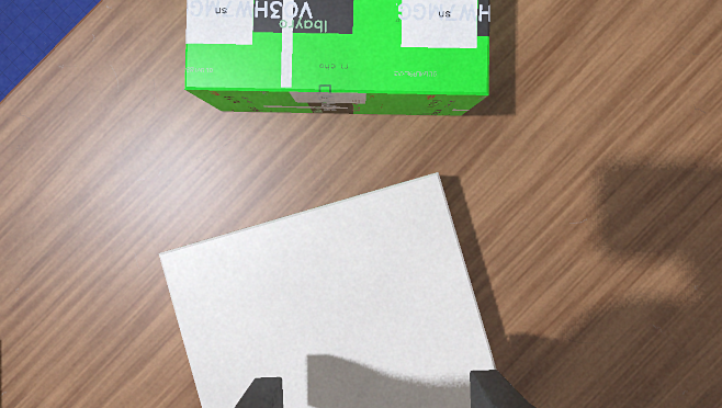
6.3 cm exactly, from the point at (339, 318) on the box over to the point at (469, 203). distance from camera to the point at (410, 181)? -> 16.9 cm.
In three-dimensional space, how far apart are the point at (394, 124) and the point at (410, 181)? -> 3.3 cm.
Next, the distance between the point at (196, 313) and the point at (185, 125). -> 6.8 cm.
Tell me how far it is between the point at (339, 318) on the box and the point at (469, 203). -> 6.3 cm.
